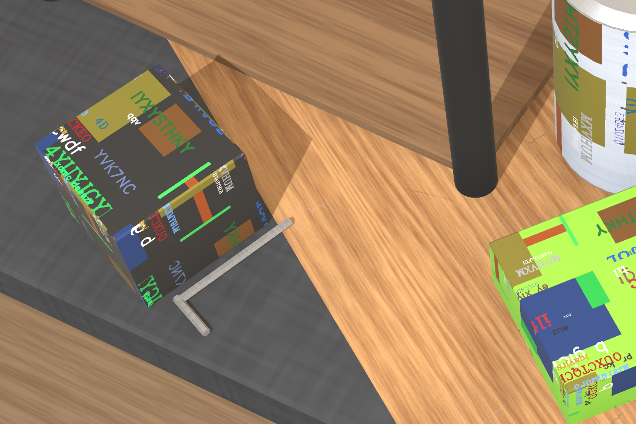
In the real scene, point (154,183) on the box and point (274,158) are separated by 7.8 centimetres, point to point.
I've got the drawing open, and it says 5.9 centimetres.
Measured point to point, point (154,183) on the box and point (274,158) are 5.9 centimetres apart.
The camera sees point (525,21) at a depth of 48.5 centimetres.
